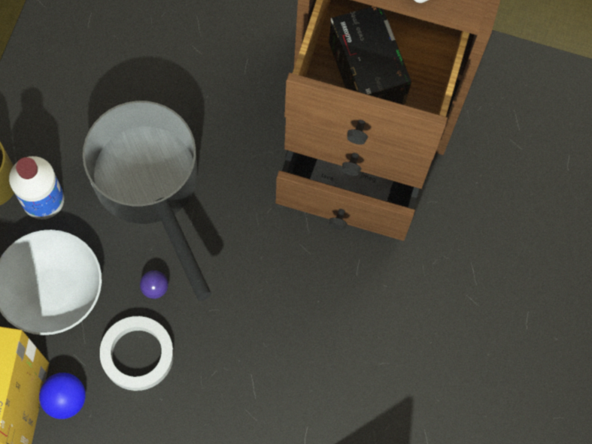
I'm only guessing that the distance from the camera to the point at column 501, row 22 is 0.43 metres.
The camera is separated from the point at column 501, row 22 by 2.99 metres.
